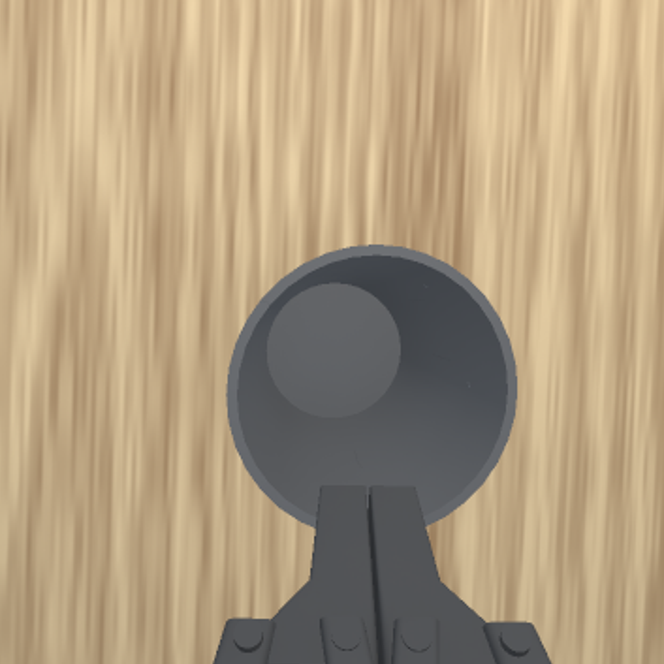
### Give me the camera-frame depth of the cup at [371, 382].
273 mm

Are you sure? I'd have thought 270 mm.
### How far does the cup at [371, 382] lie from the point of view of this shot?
273 mm

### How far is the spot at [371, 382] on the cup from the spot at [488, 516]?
76 mm

